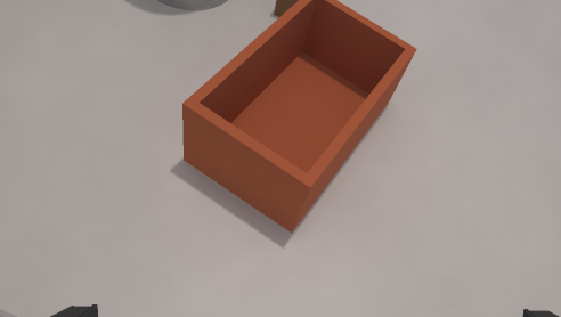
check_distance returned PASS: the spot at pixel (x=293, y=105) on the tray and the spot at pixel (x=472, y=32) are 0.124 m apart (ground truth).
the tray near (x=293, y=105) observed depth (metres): 0.219
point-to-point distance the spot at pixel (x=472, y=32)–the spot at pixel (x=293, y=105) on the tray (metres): 0.124
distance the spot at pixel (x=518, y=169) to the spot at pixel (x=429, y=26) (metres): 0.094
